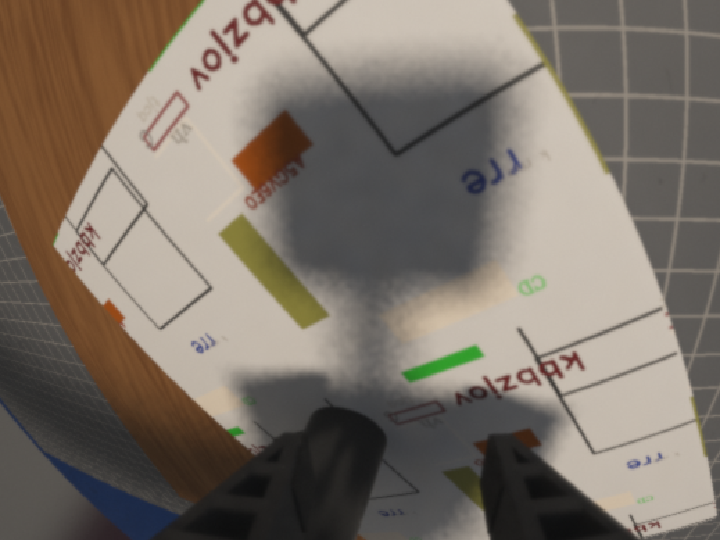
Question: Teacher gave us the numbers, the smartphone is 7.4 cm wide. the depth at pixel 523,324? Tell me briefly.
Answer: The z-distance from the camera to pixel 523,324 is 10 cm.

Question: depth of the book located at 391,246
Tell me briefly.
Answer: The book located at 391,246 sits 10 cm from the camera.

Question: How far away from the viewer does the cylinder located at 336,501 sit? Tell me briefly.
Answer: The distance from the camera to the cylinder located at 336,501 is 11.1 cm.

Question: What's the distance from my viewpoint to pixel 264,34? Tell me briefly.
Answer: The depth of pixel 264,34 is 8.1 cm.

